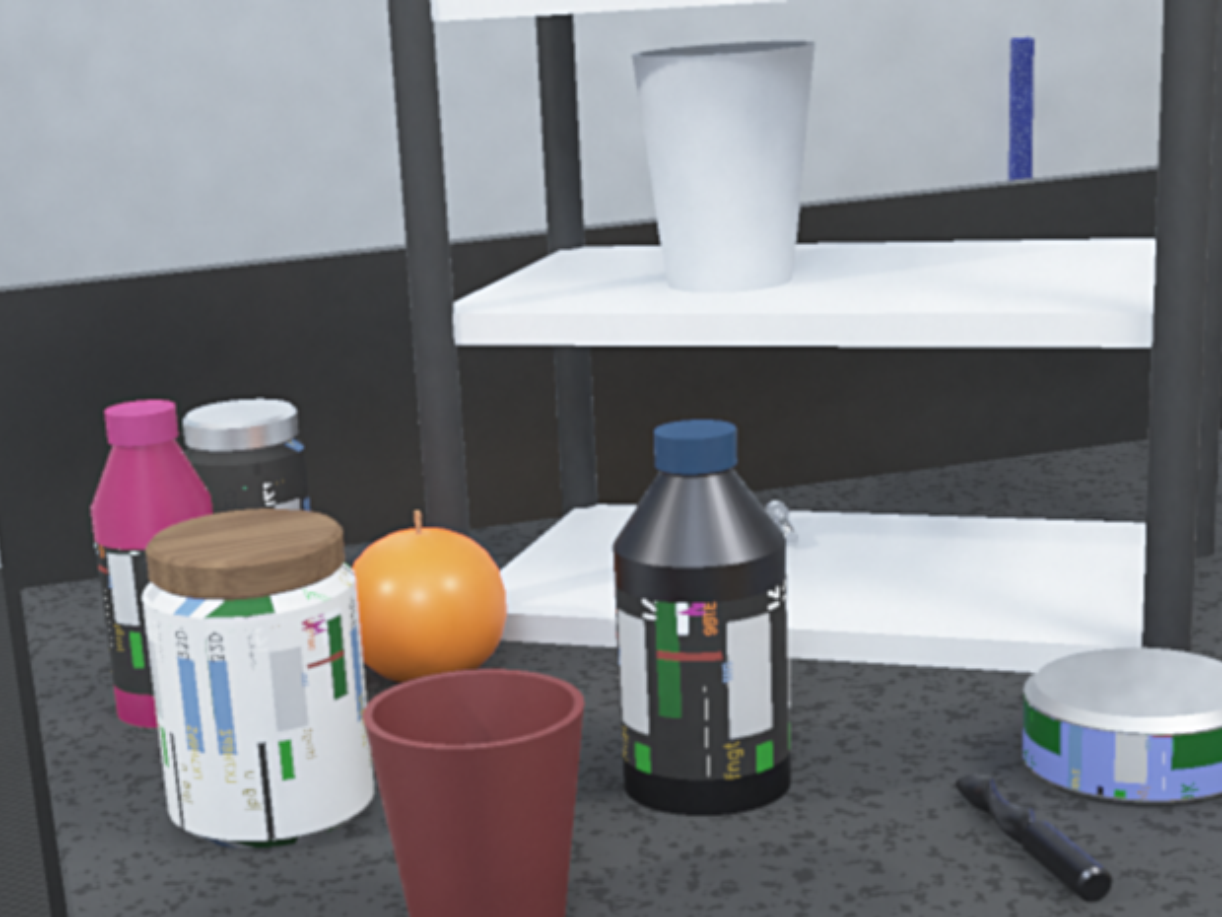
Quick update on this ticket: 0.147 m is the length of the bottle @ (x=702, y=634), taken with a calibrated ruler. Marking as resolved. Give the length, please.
You said it's 0.147 m.

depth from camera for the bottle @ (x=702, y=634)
The depth is 0.77 m.

